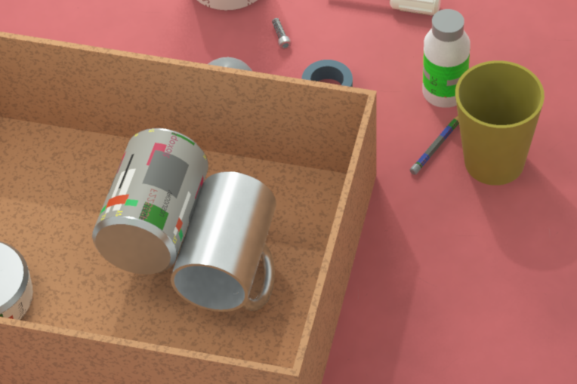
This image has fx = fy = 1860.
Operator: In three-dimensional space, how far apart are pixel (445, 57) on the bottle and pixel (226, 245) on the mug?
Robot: 0.3 meters
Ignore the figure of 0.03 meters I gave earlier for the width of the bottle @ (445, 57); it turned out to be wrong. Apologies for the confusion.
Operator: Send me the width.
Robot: 0.04 meters
